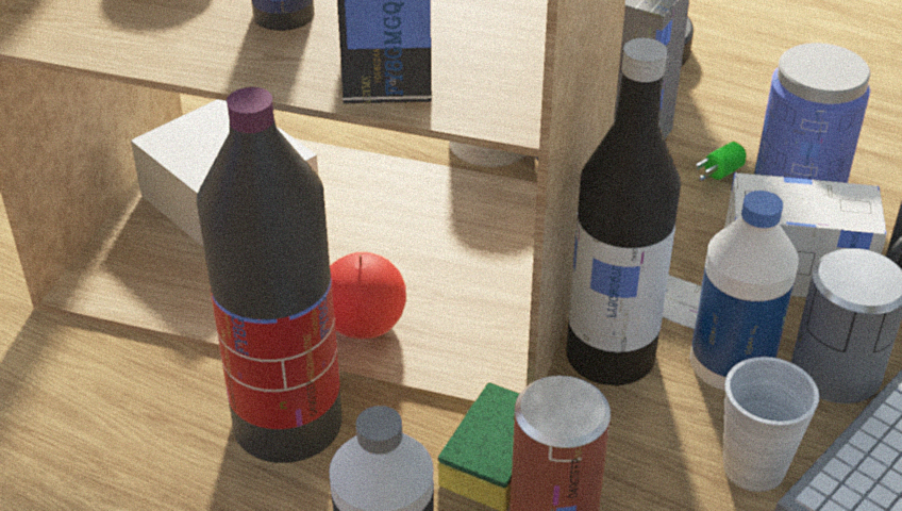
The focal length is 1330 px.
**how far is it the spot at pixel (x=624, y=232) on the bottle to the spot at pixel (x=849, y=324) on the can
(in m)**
0.193m

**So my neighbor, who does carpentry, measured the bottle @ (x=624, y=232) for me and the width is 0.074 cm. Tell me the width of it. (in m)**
It looks closer to 0.074m, so I'd double-check that 0.074 cm.

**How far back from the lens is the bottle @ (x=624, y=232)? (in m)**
0.988m

